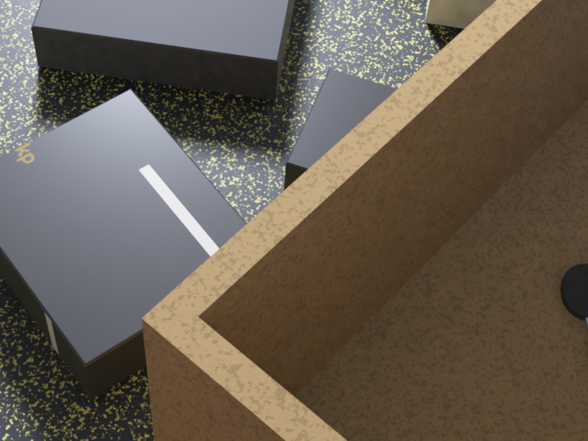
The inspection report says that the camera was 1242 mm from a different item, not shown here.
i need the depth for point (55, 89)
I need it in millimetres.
496
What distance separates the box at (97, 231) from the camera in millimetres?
428
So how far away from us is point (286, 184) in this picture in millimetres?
444
